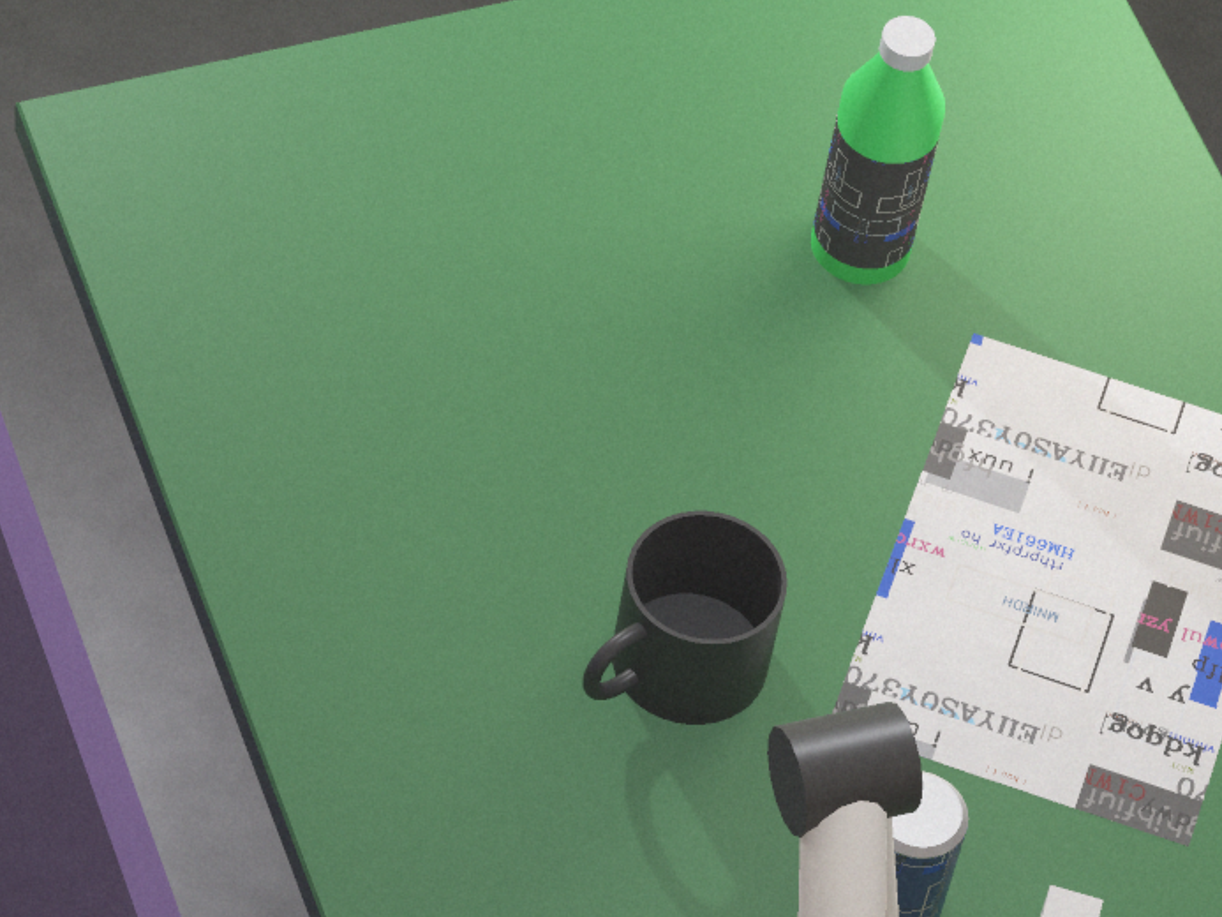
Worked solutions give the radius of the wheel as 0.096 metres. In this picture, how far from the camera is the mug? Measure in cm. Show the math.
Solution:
Real size ≈ 8.8 cm
Edges: (620, 595), (775, 639)
Size in the image = sqrt((775 - 620)^2 + (639 - 595)^2) = 161 px
Focal length ≈ 4820 px
Depth = focal length * real size / size in the image = 4820 * 8.8 / 161 = 263.5 cm
